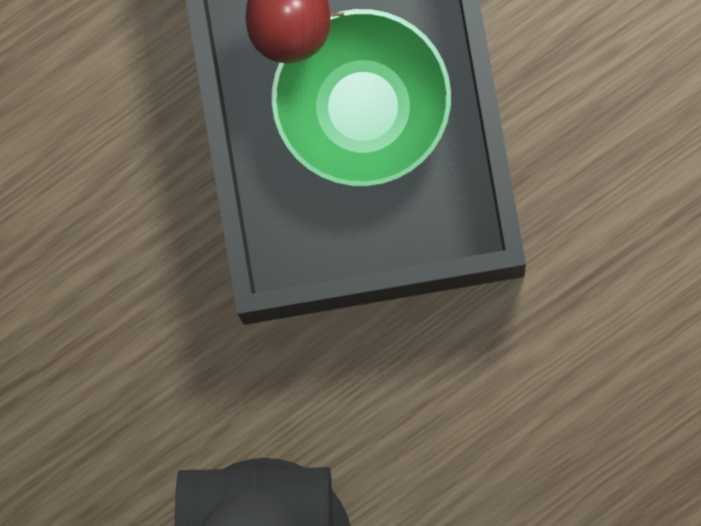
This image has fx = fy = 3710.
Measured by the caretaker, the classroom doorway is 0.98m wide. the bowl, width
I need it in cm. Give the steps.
Depth ≈ 258.4 cm
Opposite edges: (298, 160), (430, 40)
Span in pixels = √((430 - 298)² + (160 - 40)²) = 178 px
Real span = depth × span in pixels / focal length = 258.4 × 178 / 3710 = 12.4 cm
